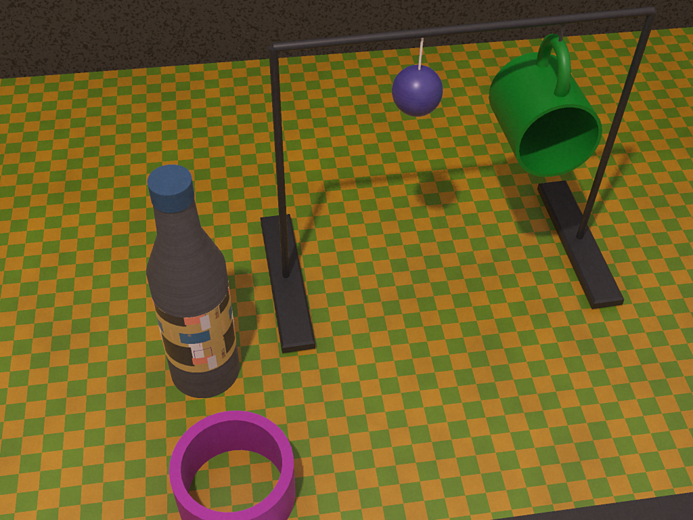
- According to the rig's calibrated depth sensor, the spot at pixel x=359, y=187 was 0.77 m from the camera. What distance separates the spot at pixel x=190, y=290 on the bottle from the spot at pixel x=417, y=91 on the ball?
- I get 0.188 m.
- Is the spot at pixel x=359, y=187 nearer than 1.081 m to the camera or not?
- yes
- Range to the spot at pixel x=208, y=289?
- That's 0.546 m.
